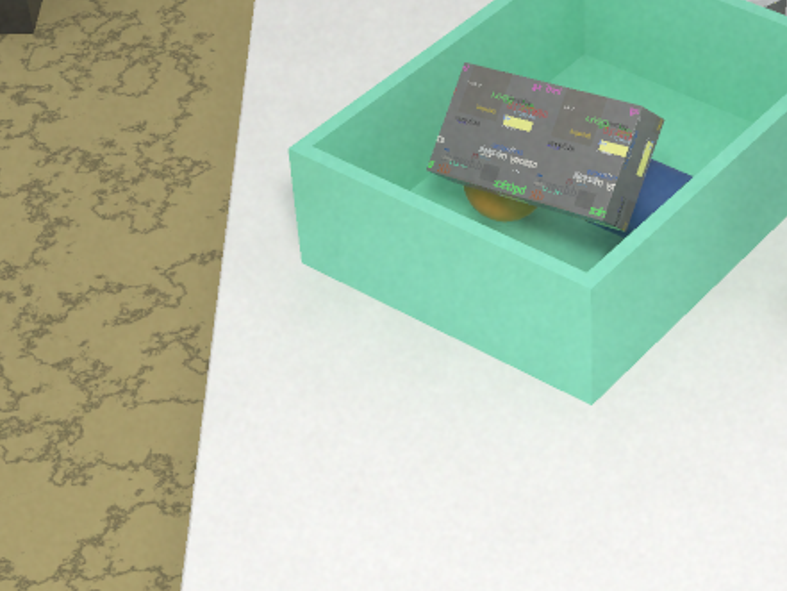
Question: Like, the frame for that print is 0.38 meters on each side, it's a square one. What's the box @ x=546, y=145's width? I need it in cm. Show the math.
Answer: Distance from the camera ≈ 171.1 cm
Edges: (528, 202), (561, 87)
Span in the image = √((561 − 528)² + (202 − 87)²) = 120 px
Focal length ≈ 2130 px
Actual span = distance from the camera × span in the image / focal length = 171.1 × 120 / 2130 = 9.6 cm
